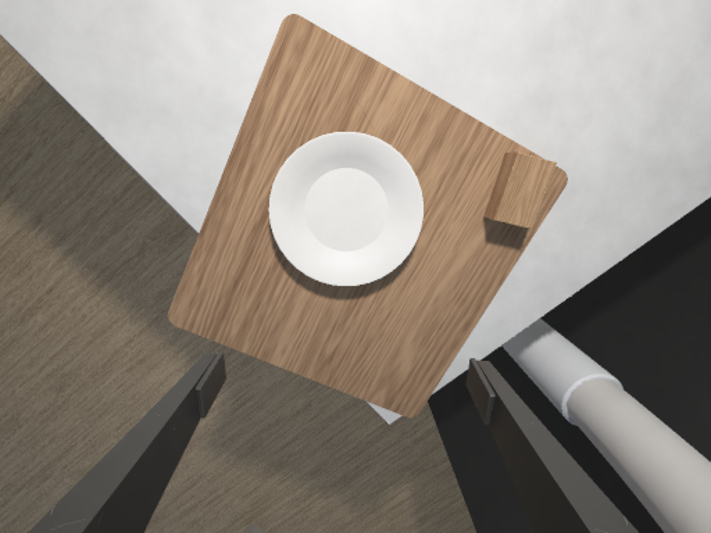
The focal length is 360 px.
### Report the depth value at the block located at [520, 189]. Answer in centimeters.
around 40.3 cm

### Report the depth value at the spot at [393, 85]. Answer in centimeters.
around 39.4 cm

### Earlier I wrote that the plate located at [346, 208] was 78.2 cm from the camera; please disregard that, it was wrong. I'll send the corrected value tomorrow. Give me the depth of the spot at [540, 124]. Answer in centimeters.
around 41.5 cm

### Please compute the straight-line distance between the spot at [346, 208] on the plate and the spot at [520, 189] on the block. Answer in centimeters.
around 19.7 cm

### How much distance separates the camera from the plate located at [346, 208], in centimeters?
around 42.7 cm

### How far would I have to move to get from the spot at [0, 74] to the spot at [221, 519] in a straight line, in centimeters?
around 177.9 cm

